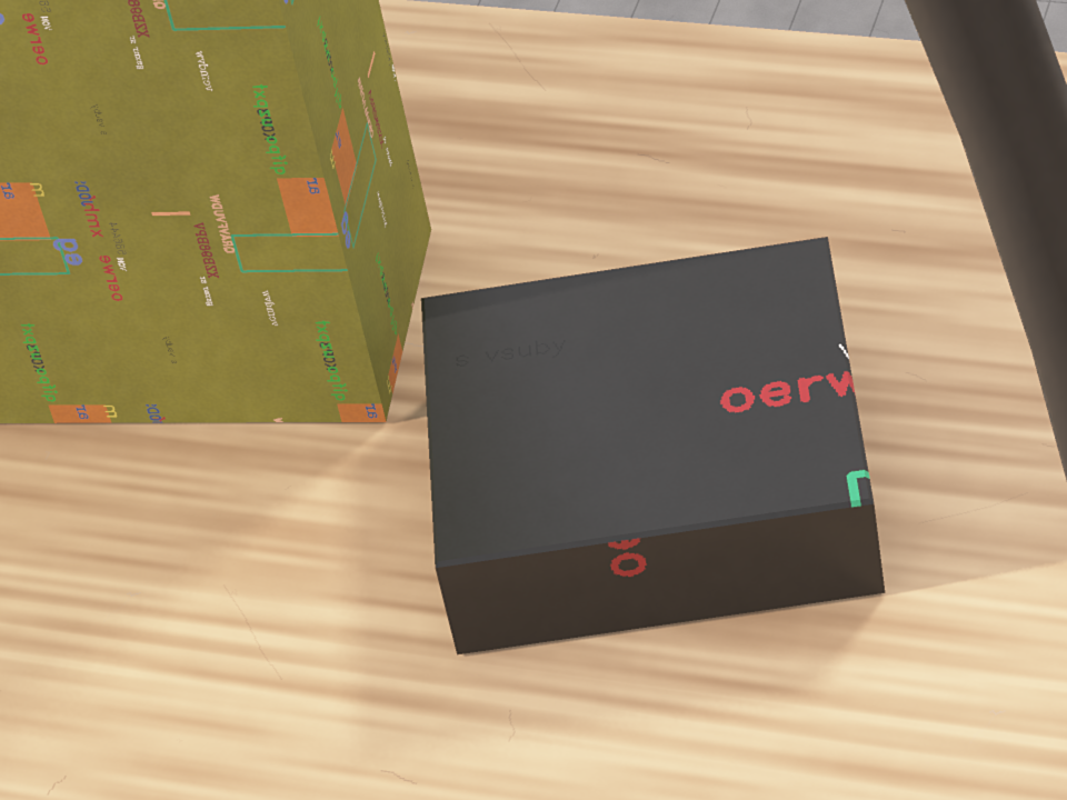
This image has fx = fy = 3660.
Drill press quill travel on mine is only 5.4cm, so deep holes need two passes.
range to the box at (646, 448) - 68.2cm
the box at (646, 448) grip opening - 8.1cm
